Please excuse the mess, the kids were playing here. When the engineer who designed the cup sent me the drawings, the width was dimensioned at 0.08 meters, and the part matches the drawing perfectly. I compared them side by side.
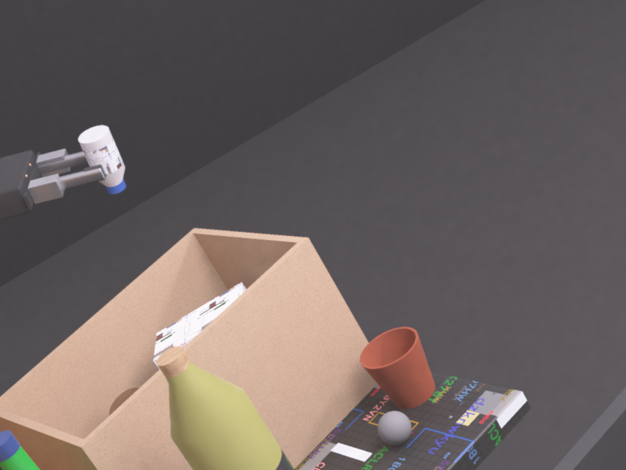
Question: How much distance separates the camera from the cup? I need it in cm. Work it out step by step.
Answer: Physical span ≈ 8.0 cm (as stated)
Edge pixels: (373, 378), (426, 360)
Span in pixels = sqrt((426 - 373)^2 + (378 - 360)^2) = 56 px
Focal length ≈ 1340 px
Depth = focal length * physical span / span in pixels = 1340 * 8.0 / 56 = 191.4 cm
